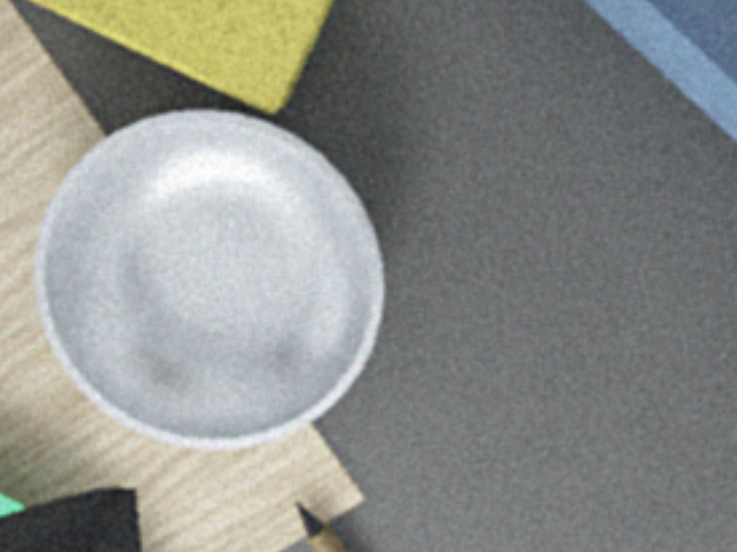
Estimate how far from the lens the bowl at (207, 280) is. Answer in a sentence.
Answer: Seen from the camera, the bowl at (207, 280) lies at a depth of 0.37 m.
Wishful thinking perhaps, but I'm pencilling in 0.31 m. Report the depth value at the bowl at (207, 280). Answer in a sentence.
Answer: The bowl at (207, 280) is at a depth of 0.37 m.
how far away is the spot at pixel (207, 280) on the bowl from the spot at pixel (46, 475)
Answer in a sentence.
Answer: Measured in 3D, the distance from the spot at pixel (207, 280) on the bowl to the spot at pixel (46, 475) is 0.094 m.
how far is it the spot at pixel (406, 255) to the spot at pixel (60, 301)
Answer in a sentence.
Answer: A straight line from the spot at pixel (406, 255) to the spot at pixel (60, 301) would be 0.112 m long.
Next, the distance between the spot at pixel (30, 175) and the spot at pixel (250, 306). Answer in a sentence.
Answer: A straight line from the spot at pixel (30, 175) to the spot at pixel (250, 306) would be 0.084 m long.
